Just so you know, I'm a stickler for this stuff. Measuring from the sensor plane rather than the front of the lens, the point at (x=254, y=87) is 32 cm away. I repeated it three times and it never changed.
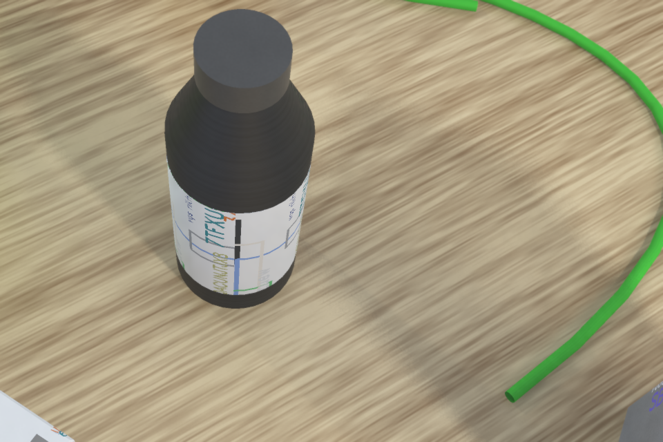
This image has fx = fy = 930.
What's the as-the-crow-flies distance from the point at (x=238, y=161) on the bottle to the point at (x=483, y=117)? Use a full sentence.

The Euclidean distance from the point at (x=238, y=161) on the bottle to the point at (x=483, y=117) measures 22 cm.

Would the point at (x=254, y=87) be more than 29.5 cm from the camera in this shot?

Yes.

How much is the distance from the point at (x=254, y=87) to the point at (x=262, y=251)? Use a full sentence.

From the point at (x=254, y=87) to the point at (x=262, y=251) it is 10.6 cm.

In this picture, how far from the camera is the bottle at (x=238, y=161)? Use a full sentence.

The range from the camera to the bottle at (x=238, y=161) is 34.9 cm.

